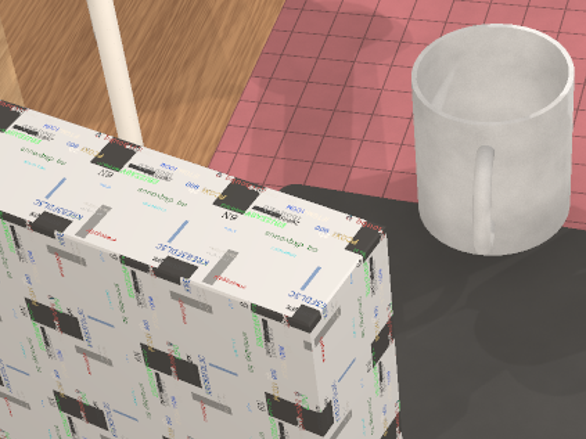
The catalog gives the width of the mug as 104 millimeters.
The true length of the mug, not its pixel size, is 158 millimeters.
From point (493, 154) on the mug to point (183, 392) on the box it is 415 millimeters.
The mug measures 104 millimeters across.
